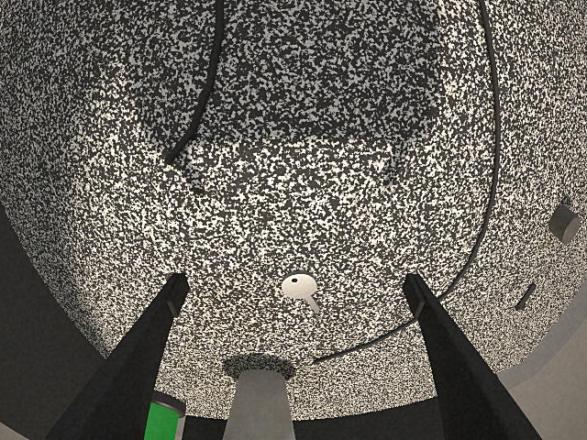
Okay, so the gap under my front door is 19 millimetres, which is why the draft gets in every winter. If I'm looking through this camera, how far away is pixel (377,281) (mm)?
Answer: around 183 millimetres
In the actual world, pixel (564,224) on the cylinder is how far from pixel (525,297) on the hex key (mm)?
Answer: around 114 millimetres
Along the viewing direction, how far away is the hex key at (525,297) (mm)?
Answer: around 212 millimetres
